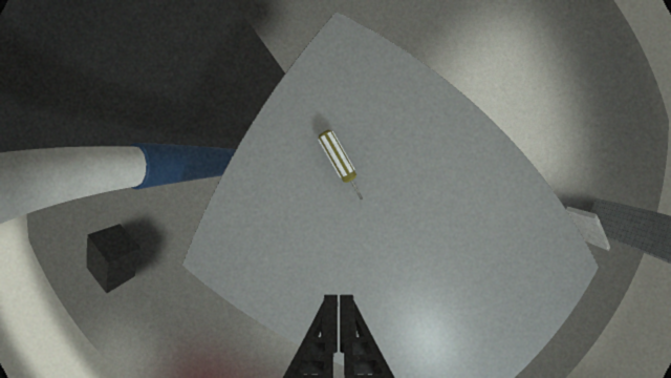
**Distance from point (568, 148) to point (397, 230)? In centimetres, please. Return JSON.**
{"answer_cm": 182.9}

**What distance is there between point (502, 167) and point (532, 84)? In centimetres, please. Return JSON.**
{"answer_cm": 143.7}

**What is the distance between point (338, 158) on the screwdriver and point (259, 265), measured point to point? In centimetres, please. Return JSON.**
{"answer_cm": 21.6}

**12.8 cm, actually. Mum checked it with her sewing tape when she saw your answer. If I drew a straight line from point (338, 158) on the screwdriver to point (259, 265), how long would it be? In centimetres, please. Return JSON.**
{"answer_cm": 12.8}

